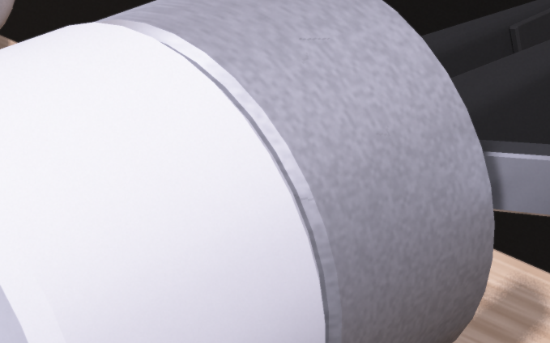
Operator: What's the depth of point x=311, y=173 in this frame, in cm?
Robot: 23.5 centimetres
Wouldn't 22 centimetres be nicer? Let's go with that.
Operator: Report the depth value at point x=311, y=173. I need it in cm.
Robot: 23.5 centimetres
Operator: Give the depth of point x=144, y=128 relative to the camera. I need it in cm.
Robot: 22.4 centimetres
